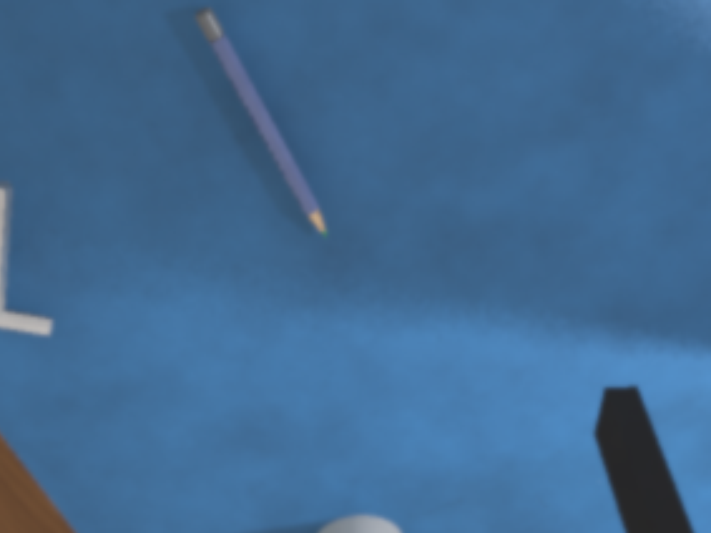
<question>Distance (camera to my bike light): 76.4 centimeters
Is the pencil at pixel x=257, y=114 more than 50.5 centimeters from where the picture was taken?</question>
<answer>No.</answer>
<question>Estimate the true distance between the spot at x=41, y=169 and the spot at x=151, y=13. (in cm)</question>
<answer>About 9.4 centimeters.</answer>
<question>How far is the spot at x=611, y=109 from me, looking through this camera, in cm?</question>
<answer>About 43.3 centimeters.</answer>
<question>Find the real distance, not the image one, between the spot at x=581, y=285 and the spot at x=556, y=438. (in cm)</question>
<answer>About 11.8 centimeters.</answer>
